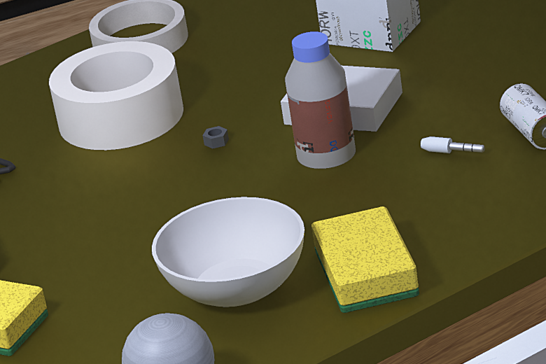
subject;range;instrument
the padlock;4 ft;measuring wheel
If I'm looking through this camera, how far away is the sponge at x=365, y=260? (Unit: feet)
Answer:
About 5.1 ft
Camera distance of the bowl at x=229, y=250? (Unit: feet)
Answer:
About 5.4 ft
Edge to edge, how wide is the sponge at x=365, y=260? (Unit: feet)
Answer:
About 0.2 ft
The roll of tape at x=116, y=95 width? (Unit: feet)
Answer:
About 0.4 ft
